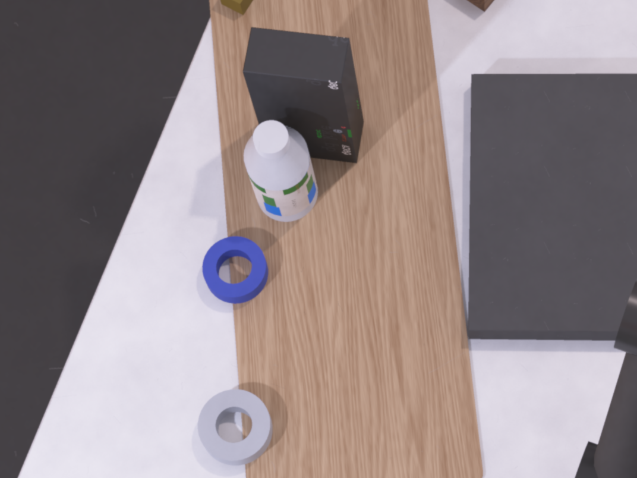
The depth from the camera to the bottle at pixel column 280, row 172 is 1.68 m.
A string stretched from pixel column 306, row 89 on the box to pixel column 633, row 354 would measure 0.4 m.
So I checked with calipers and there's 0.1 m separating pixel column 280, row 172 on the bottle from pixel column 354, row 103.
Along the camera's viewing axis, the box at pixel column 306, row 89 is 1.72 m out.
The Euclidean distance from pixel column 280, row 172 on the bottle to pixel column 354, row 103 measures 0.1 m.
